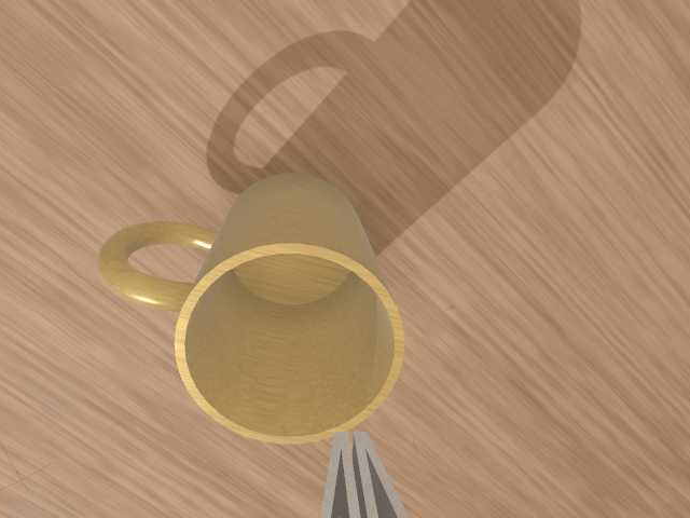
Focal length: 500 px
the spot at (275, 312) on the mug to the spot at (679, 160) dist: 20.4 centimetres.
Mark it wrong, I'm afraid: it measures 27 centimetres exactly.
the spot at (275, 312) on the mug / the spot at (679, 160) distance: 27 centimetres.
